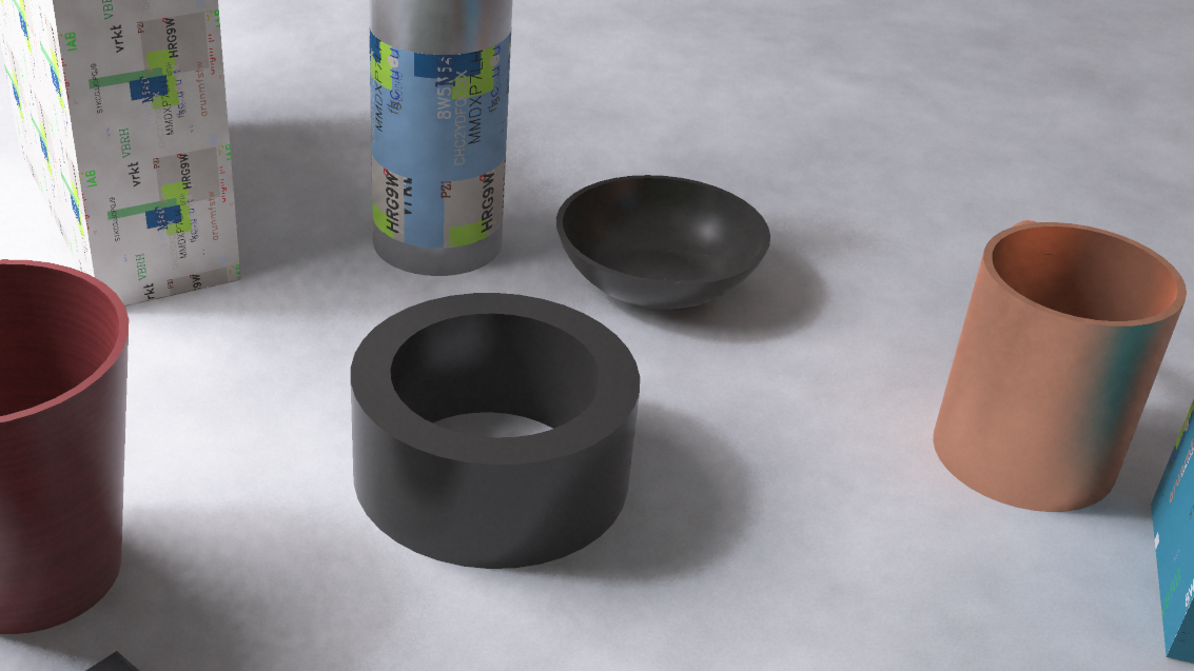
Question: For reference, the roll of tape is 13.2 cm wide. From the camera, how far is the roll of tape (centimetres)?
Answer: 65.7 centimeters.

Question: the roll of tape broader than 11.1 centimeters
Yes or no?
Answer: Yes.

